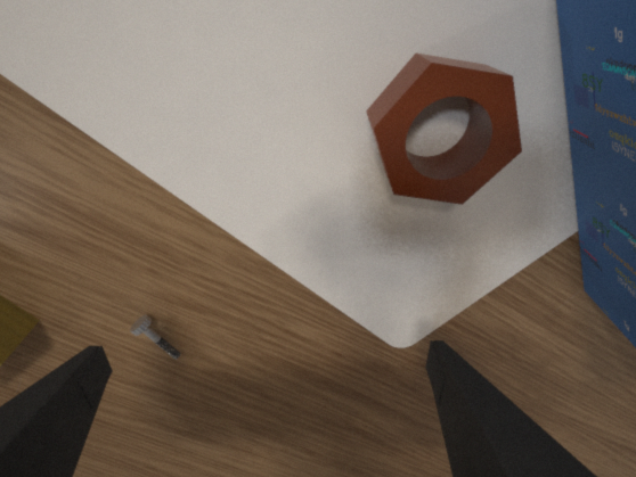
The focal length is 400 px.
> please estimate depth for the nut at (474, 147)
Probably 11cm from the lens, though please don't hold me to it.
About 12.6cm.
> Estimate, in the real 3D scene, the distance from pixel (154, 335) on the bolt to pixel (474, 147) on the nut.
About 15.1cm.
